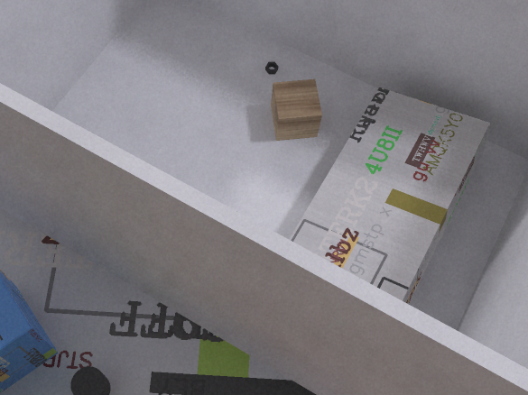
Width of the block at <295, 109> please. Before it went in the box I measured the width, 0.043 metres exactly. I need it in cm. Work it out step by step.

Actual size = 4.3 cm (your figure)
There's nothing to calculate: the width is 4.3 cm.
